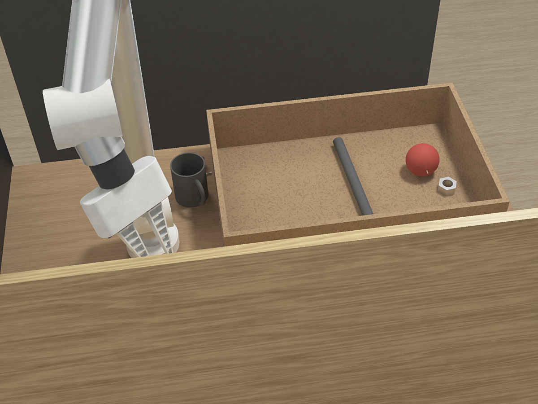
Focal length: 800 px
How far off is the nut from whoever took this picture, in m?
Around 1.85 m.
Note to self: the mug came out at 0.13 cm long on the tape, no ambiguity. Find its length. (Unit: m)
It looks closer to 0.13 m, so I'd double-check that 0.13 cm.
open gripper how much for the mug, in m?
Around 0.08 m.
